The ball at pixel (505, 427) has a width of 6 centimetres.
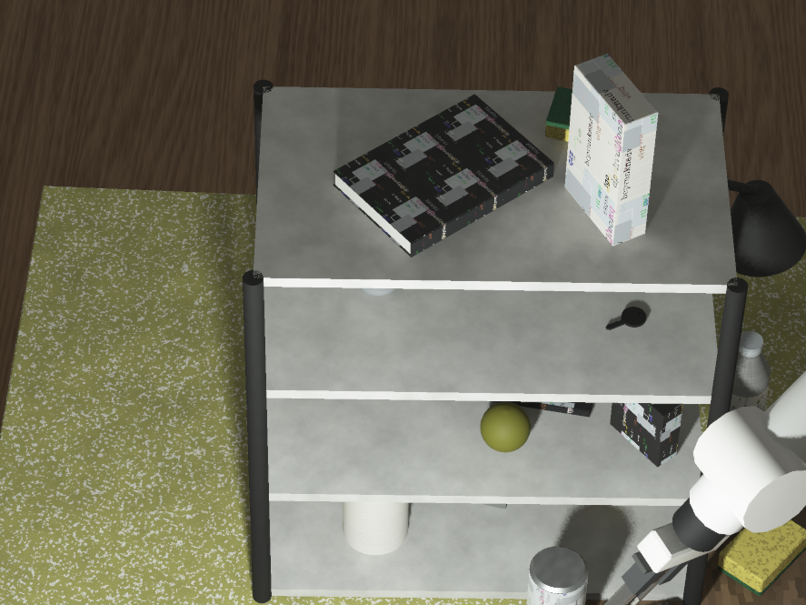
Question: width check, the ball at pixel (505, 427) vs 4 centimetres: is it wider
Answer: Yes

